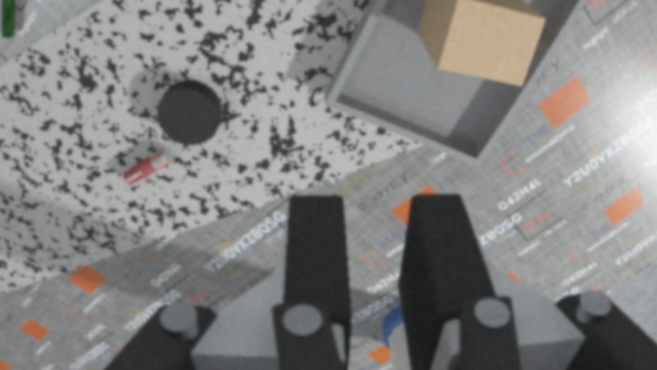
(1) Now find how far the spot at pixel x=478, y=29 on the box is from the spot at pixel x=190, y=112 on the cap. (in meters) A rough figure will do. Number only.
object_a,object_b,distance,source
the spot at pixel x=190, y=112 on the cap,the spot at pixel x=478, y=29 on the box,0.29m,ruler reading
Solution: 0.29
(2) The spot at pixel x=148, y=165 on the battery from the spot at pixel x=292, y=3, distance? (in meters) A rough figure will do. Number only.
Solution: 0.24
